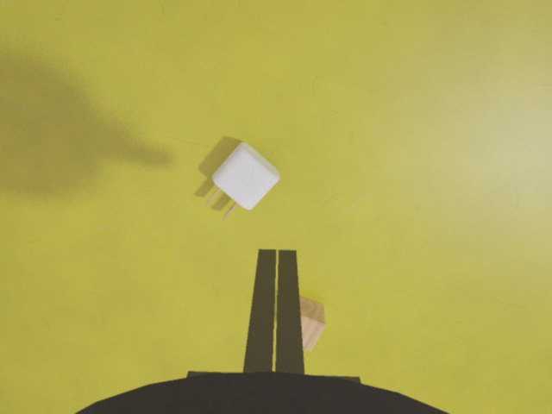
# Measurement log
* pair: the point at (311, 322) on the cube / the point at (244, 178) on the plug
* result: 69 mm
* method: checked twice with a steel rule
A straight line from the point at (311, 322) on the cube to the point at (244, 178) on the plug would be 69 mm long.
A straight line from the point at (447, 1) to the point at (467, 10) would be 8 mm long.
